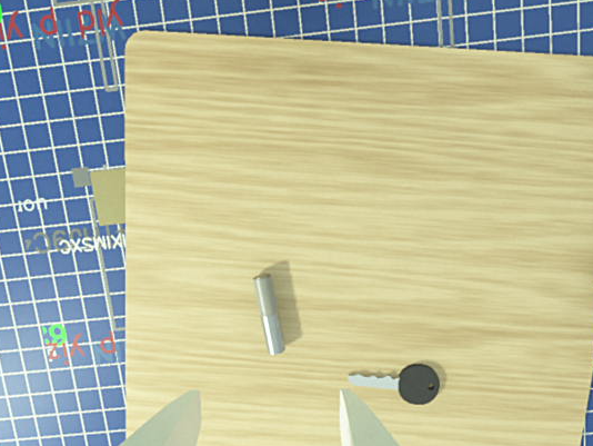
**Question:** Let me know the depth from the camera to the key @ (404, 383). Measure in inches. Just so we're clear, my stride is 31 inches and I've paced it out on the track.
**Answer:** 9.8

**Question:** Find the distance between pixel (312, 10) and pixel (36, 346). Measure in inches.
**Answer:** 9.7

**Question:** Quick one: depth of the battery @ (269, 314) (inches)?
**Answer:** 9.4

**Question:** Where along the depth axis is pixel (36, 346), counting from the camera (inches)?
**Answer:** 10.3

